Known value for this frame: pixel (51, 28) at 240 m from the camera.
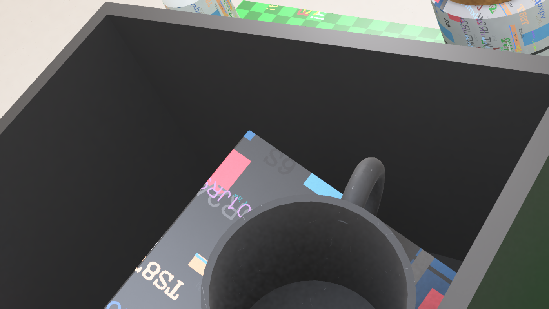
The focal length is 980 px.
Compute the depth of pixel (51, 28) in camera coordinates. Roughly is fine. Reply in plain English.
That 240 m doesn't fit this picture. I'd estimate 243 cm.
